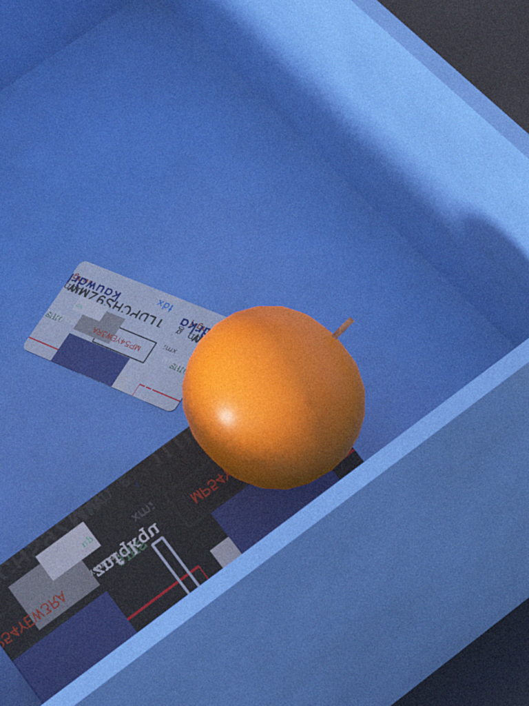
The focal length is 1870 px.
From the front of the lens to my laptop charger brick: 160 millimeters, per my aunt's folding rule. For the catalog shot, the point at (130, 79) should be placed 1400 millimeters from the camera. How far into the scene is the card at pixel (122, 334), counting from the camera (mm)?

approximately 869 millimeters

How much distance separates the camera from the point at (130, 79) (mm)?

approximately 951 millimeters

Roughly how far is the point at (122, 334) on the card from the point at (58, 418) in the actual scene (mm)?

approximately 50 millimeters

